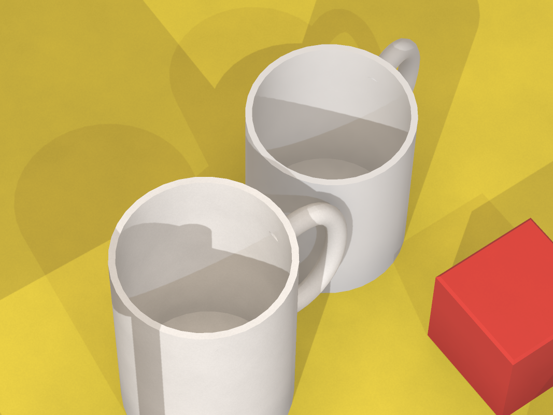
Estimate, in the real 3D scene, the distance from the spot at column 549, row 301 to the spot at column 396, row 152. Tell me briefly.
11.1 cm or so.
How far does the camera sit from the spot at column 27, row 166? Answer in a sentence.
The camera is 106.4 cm from the spot at column 27, row 166.
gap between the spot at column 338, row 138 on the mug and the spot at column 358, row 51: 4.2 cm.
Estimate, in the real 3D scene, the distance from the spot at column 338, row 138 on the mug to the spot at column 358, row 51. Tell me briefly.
Straight line: 4.2 cm.
